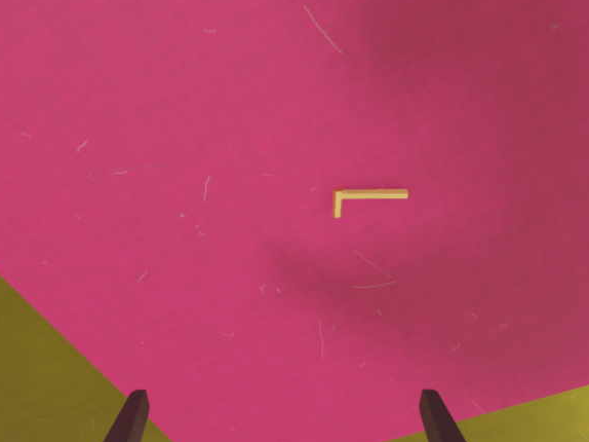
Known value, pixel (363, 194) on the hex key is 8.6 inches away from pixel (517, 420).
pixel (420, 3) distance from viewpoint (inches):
6.8
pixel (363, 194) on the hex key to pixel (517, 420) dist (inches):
8.6
